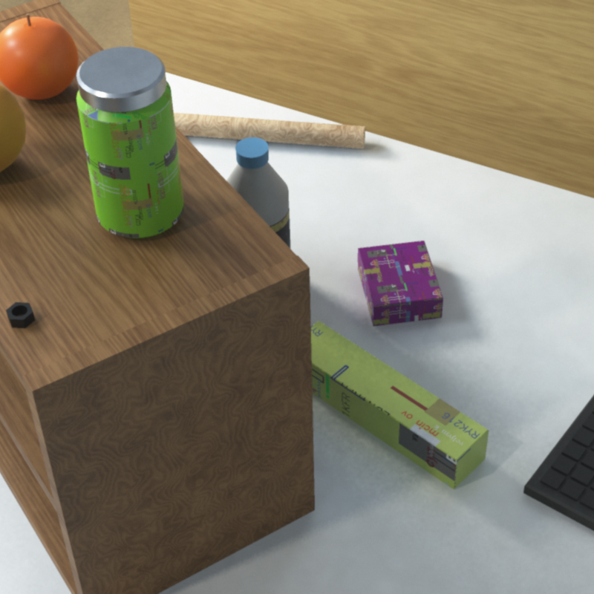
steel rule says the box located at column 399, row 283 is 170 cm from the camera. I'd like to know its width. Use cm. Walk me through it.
Depth = 170.0 cm, as given
Endpoints: (363, 287), (435, 278)
Size in pixels = sqrt((435 - 363)**2 + (287 - 278)**2) = 73 px
Focal length ~ 1300 px
Actual size = depth * size in pixels / focal length = 170.0 * 73 / 1300 = 9.5 cm
